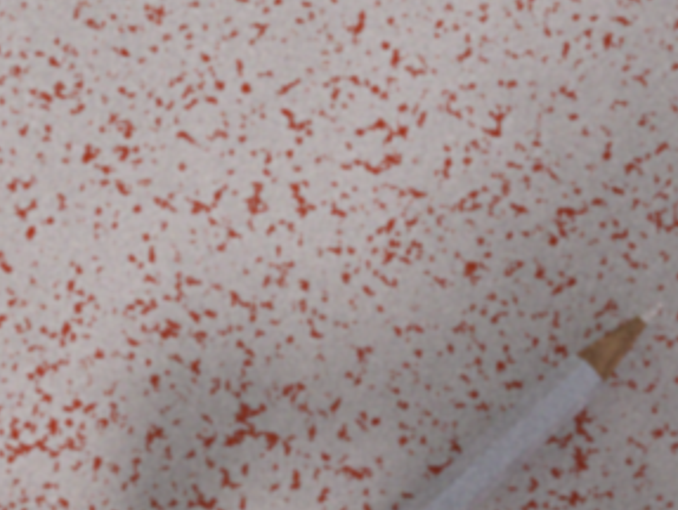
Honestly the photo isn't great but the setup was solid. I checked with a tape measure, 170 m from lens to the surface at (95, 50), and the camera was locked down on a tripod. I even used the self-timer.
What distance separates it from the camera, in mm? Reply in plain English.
Roughly 173 millimeters. The 170 m figure must have the wrong number or unit.
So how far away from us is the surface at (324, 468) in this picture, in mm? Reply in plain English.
Looks like 165 millimeters.
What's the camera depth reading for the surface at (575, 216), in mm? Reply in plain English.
Estimated at 168 millimeters.
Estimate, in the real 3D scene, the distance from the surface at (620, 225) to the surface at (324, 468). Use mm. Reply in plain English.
66 millimeters or so.
